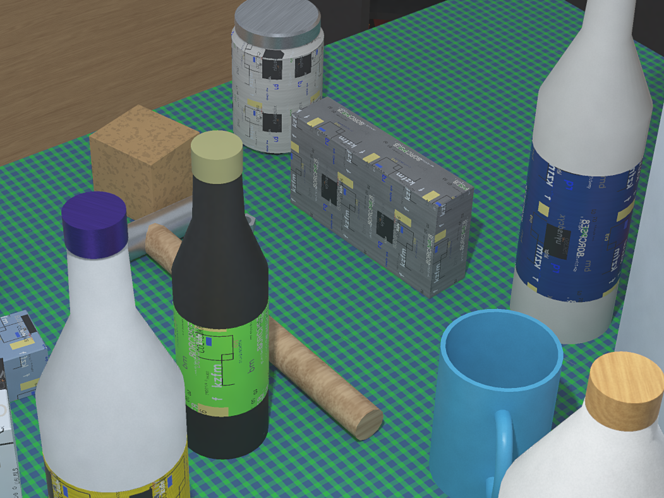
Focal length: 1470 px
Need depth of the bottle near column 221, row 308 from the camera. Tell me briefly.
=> Roughly 88.8 cm.
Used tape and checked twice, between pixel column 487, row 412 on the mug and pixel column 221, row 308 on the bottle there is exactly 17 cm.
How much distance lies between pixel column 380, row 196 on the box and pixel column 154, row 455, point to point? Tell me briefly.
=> Straight line: 39.4 cm.
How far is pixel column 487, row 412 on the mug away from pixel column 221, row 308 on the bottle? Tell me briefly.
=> Based on your figure, 17 cm.
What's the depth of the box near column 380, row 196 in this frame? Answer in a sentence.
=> That's 107.6 cm.
